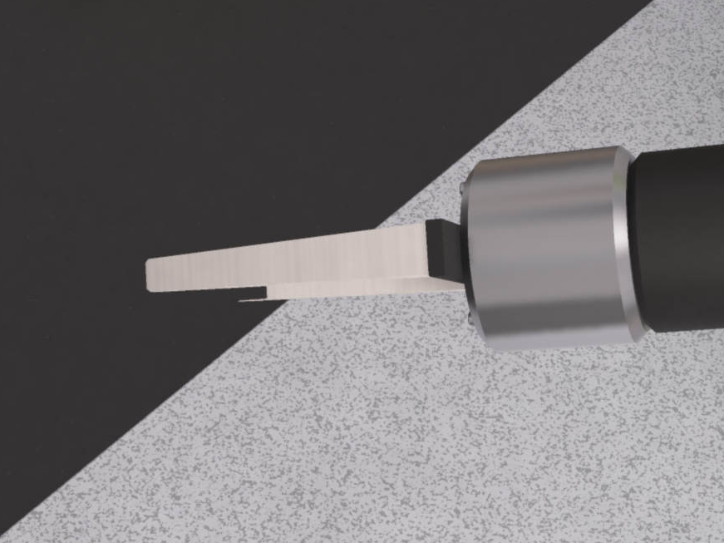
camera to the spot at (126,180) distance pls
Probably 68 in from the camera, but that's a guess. 83 in
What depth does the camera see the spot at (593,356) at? 39.4 in
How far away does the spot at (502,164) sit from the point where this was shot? 21.1 in
